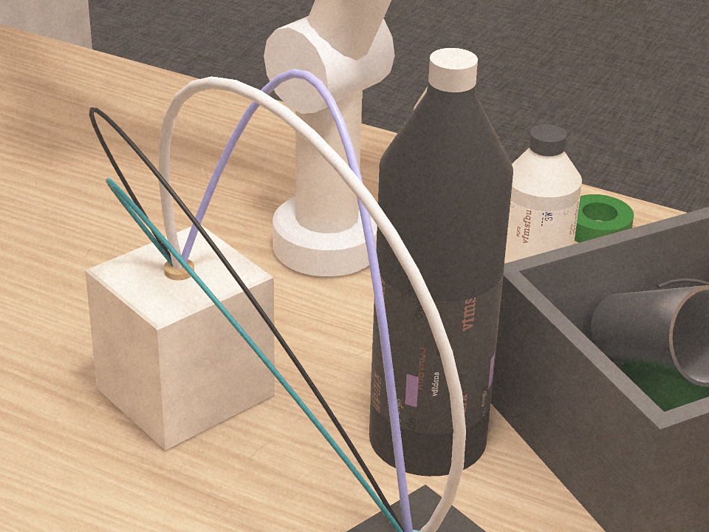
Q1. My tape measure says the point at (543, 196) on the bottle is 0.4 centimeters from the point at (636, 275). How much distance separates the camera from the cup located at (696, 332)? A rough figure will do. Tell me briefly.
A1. 107 centimeters.

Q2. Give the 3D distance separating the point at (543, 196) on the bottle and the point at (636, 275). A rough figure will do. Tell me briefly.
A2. I think there's been a mix-up: it looks like 11 centimeters, not 0.4 centimeters.

